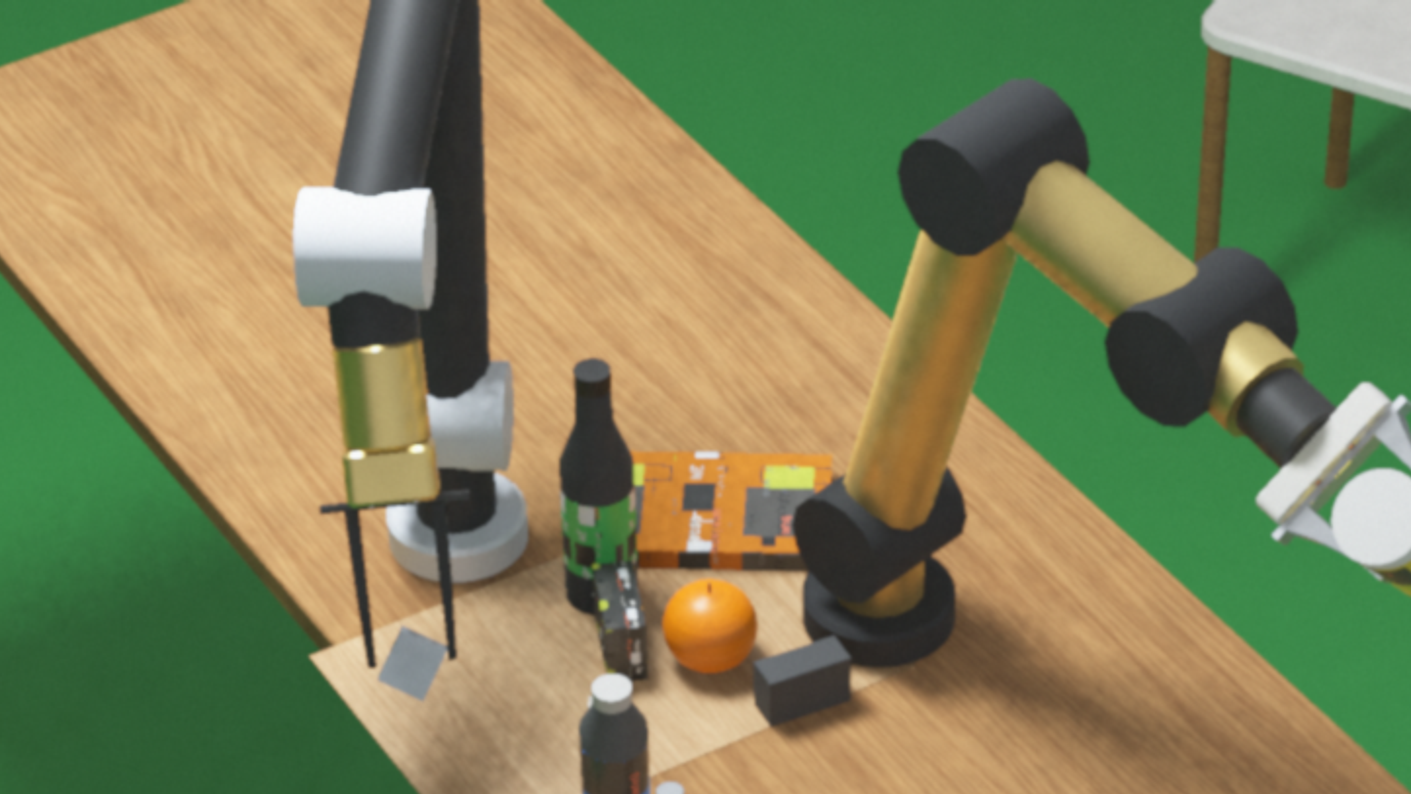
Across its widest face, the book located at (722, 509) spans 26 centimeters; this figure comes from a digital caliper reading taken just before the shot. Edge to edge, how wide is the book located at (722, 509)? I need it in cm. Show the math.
Real size ≈ 26.0 cm (given)
There's nothing to calculate: the width is 26.0 cm.
